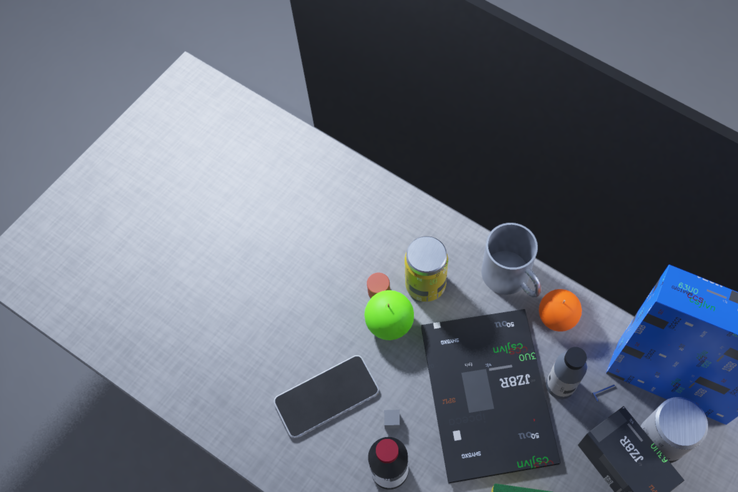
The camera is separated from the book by 129.2 cm.
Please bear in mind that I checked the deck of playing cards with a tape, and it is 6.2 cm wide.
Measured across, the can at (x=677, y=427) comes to 8.1 cm.
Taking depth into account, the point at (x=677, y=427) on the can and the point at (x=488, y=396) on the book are 28.1 cm apart.
